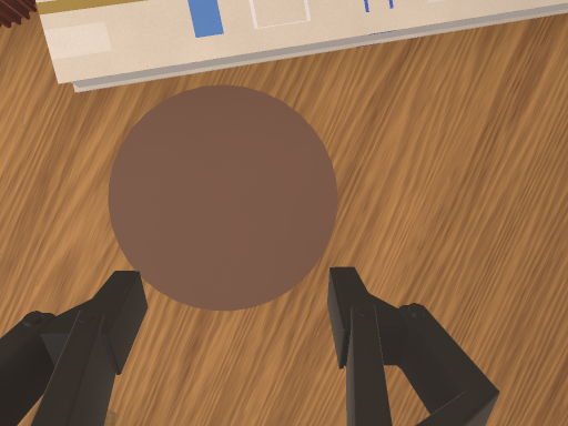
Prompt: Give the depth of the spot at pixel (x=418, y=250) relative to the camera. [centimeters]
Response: 17.9

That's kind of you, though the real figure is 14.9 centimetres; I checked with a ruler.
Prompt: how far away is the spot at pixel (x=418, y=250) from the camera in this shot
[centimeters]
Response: 14.9

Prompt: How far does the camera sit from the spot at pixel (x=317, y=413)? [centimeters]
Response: 15

